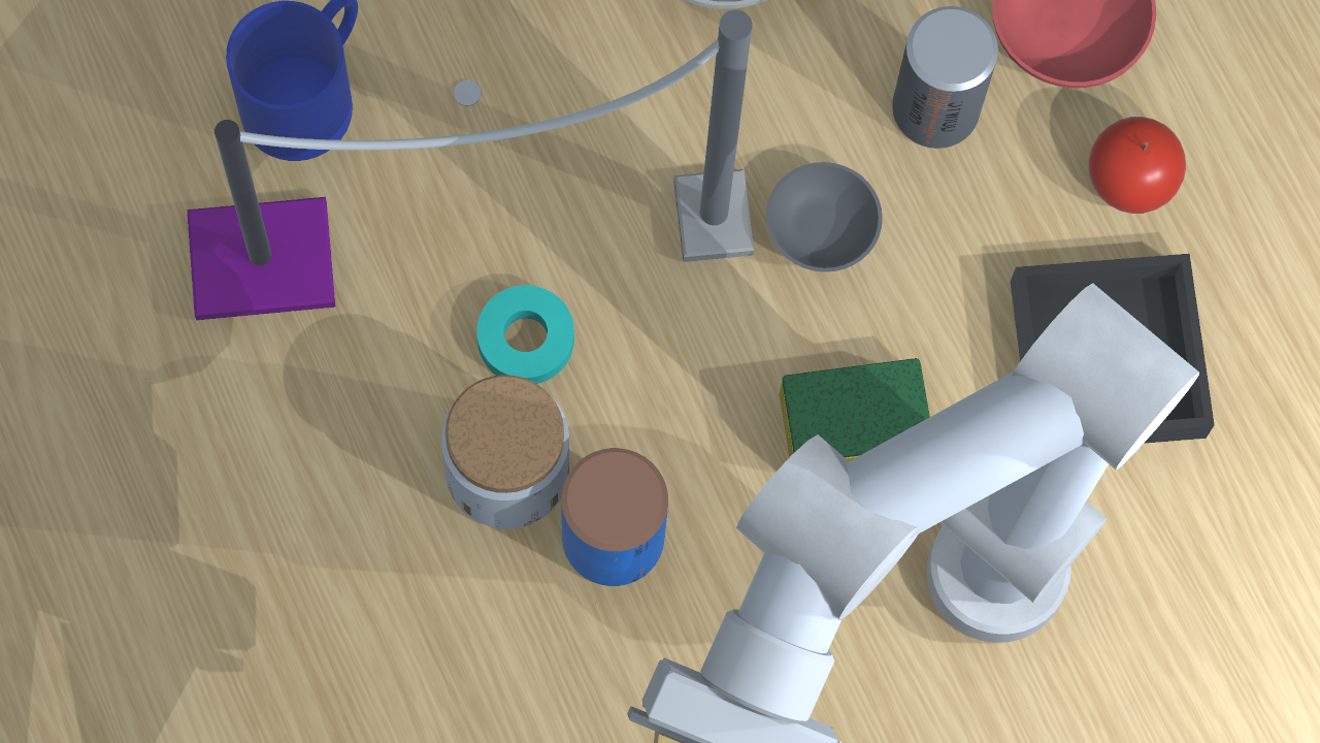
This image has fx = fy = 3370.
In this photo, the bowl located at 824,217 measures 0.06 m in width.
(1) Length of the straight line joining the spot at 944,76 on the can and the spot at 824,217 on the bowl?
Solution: 0.11 m
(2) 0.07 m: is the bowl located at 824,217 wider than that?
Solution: No
